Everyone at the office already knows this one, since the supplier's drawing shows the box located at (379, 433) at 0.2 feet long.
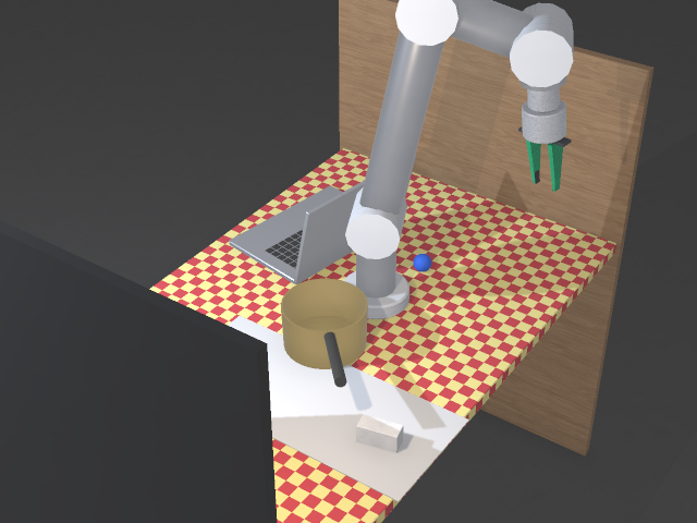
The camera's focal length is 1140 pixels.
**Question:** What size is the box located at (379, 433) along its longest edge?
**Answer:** 0.2 feet.

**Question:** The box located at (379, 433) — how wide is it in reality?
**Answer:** 0.1 feet.

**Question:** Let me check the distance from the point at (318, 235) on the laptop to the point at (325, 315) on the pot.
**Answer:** 0.4 feet.

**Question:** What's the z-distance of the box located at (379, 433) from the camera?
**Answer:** 4.7 feet.

